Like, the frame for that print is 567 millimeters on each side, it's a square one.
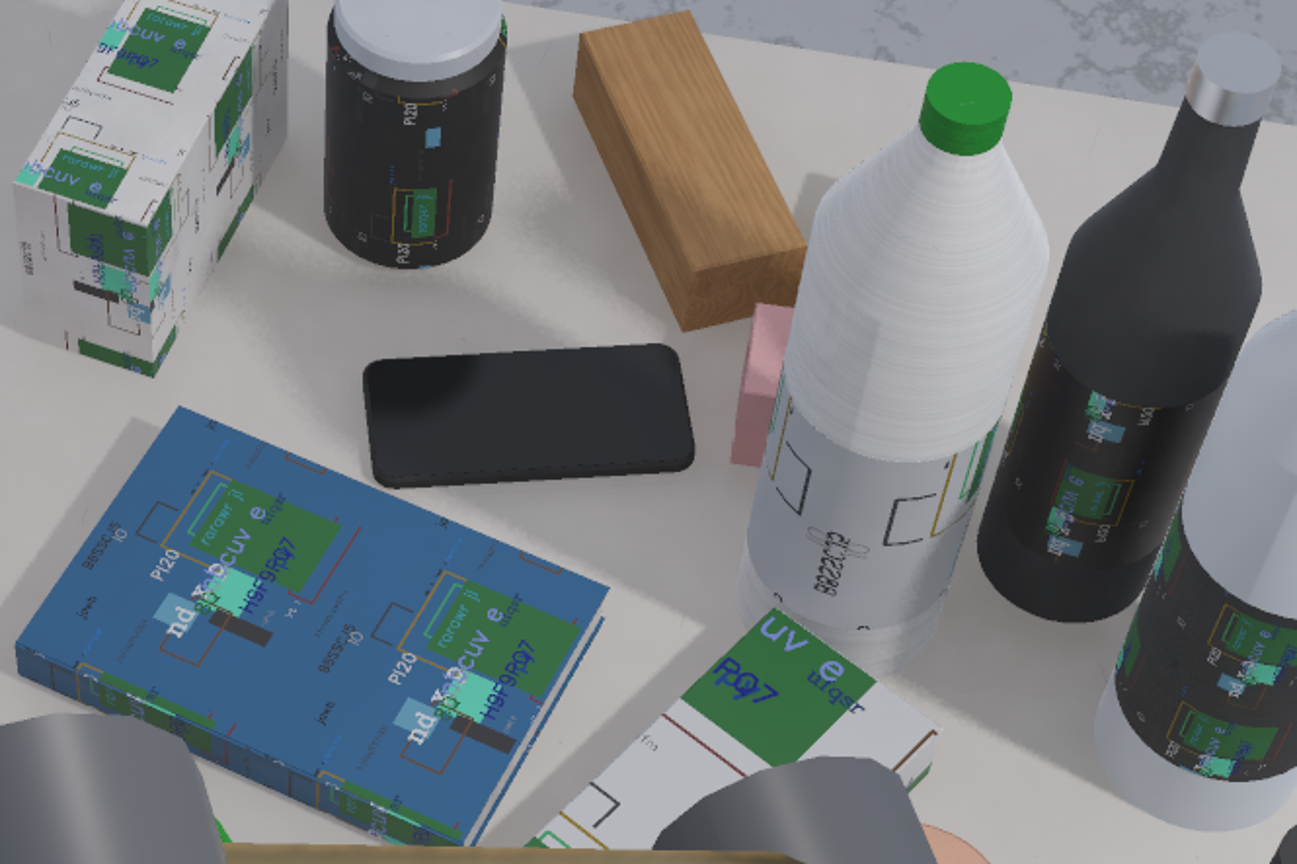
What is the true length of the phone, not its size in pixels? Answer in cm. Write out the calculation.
Distance ~ 143.4 cm
Endpoints: (367, 425), (686, 406)
Span in the image = sqrt((686 - 367)**2 + (425 - 406)**2) = 320 px
Focal length ~ 3210 px
True span = distance * span in the image / focal length = 143.4 * 320 / 3210 = 14.3 cm
